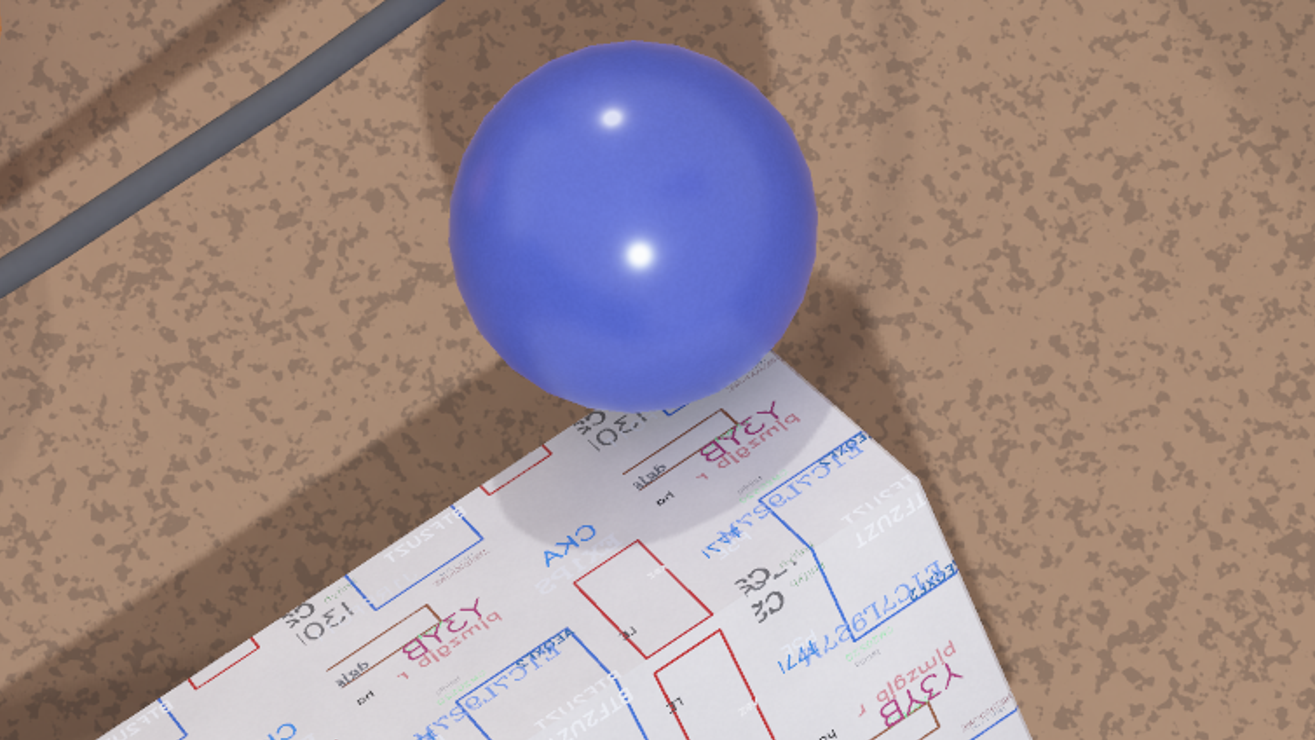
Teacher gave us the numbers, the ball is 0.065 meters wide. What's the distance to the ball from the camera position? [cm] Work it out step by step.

Physical span = 6.5 cm (your figure)
Endpoints: (502, 357), (763, 96)
Span in pixels = sqrt((763 - 502)**2 + (357 - 96)**2) = 369 px
Focal length ~ 4540 px
Distance from the camera = focal length * physical span / span in pixels = 4540 * 6.5 / 369 = 80.0 cm
